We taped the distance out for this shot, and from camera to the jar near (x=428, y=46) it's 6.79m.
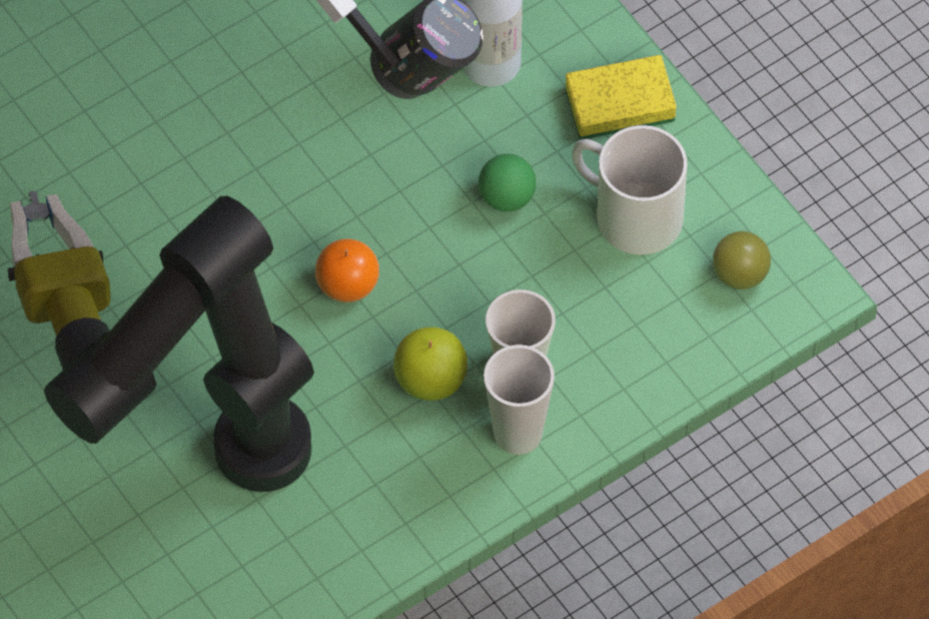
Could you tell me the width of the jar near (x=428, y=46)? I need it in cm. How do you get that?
Distance from the camera = 679.0 cm, as given
Edge pixels: (402, 17), (449, 77)
Apparent size = √((449 - 402)² + (77 - 17)²) = 76 px
Focal length ≈ 5670 px
Physical size = distance from the camera × apparent size / focal length = 679.0 × 76 / 5670 = 9.1 cm
